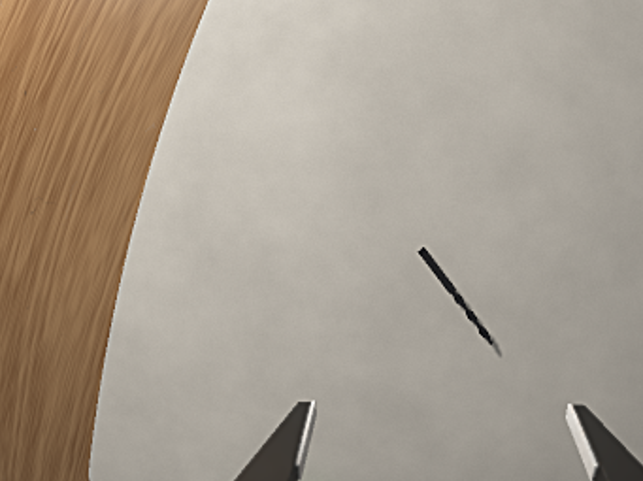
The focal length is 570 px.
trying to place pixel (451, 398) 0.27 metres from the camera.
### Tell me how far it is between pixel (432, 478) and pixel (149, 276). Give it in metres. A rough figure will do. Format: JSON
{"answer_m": 0.2}

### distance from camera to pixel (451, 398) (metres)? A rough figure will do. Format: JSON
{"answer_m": 0.29}

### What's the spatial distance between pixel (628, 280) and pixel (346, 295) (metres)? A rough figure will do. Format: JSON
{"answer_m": 0.15}

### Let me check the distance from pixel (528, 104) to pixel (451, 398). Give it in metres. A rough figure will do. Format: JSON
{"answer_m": 0.16}

